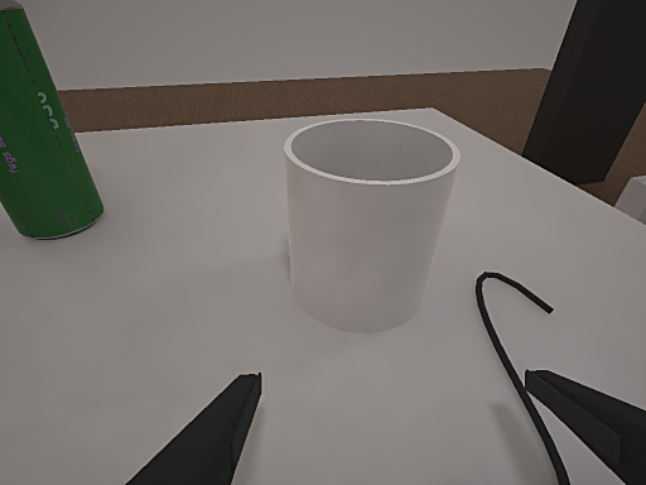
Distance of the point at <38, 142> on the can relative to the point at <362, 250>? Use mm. 199mm
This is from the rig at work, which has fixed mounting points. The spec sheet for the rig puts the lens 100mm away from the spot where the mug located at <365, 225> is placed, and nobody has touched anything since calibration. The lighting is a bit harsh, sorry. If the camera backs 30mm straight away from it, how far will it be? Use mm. 130mm
